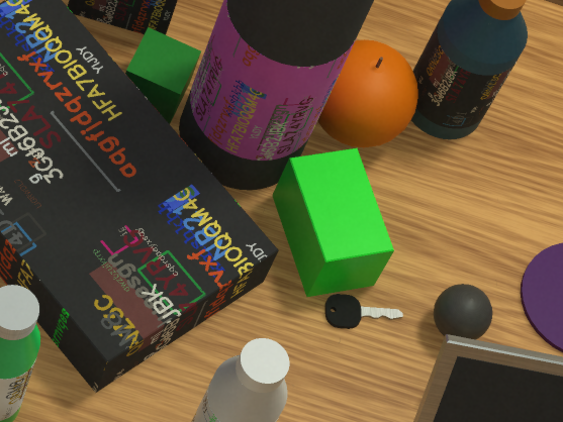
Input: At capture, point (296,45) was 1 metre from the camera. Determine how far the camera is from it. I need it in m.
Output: 1 metre.
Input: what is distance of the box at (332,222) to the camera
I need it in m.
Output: Around 1.1 metres.
